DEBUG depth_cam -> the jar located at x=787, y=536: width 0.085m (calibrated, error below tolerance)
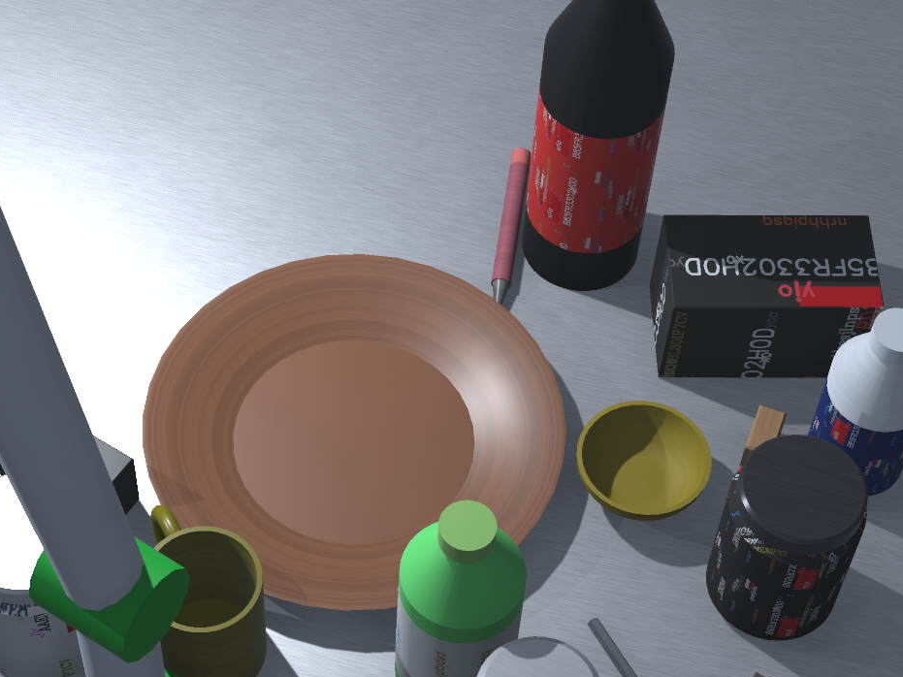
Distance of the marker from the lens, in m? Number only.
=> 1.625
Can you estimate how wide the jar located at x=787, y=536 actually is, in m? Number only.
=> 0.085
